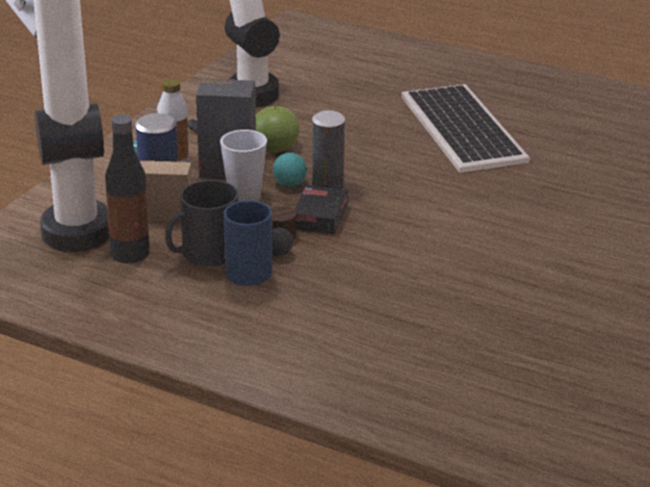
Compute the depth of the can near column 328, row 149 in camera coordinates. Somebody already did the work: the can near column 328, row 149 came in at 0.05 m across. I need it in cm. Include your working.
Actual size = 5.0 cm (given)
Endpoints: (312, 150), (344, 150)
Size in pixels = 344 - 312 = 32 px
Focal length ≈ 1380 px
Distance from the camera = focal length × actual size / size in pixels = 1380 × 5.0 / 32 = 215.6 cm
